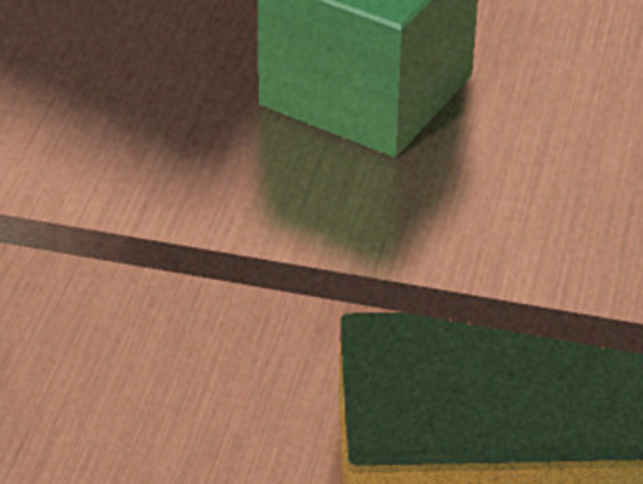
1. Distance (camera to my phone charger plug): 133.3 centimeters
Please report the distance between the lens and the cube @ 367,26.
34 centimeters
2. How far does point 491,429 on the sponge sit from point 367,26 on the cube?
26 centimeters
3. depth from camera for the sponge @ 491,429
58.1 centimeters
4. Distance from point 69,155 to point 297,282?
4.8 centimeters
